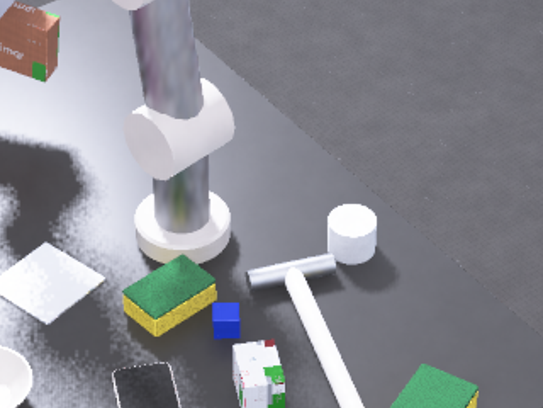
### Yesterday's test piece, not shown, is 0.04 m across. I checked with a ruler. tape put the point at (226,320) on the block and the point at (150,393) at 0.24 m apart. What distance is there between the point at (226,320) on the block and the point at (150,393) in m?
I'll go with the given 0.24 m.

